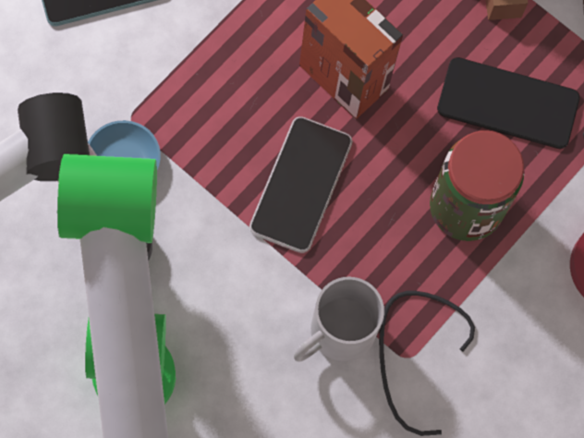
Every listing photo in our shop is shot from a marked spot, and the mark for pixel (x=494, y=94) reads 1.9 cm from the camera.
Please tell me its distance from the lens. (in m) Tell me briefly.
About 1.9 m, going by the photo. Is 1.9 cm a typo?
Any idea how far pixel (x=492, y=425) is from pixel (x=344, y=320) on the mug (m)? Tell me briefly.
Around 0.2 m, point to point.
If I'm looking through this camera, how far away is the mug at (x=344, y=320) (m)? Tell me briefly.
Roughly 1.8 m.
